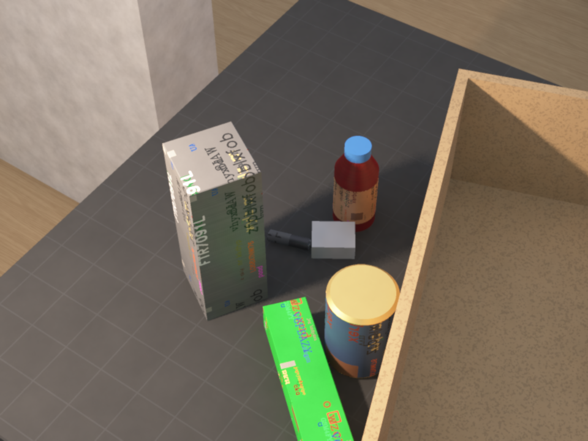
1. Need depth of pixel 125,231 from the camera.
112.3 centimetres.
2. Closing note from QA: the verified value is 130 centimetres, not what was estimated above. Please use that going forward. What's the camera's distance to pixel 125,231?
130 centimetres.
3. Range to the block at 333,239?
125.5 centimetres.
